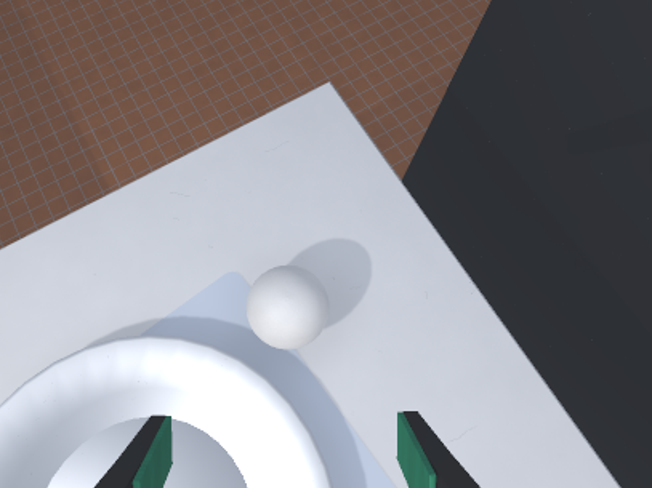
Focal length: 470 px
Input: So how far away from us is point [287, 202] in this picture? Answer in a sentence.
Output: Along the camera's viewing axis, point [287, 202] is 399 millimeters out.
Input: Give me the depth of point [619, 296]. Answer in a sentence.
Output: Along the camera's viewing axis, point [619, 296] is 573 millimeters out.
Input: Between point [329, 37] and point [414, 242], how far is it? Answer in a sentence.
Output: The direct distance between point [414, 242] and point [329, 37] works out to 1194 millimeters.
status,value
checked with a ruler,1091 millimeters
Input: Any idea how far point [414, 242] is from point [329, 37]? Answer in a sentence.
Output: A straight line from point [414, 242] to point [329, 37] would be 1091 millimeters long.
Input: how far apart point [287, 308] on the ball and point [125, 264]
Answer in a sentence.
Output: Going straight from point [287, 308] on the ball to point [125, 264] covers 141 millimeters.
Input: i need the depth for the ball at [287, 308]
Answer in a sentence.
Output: The distance from the camera to the ball at [287, 308] is 287 millimeters.
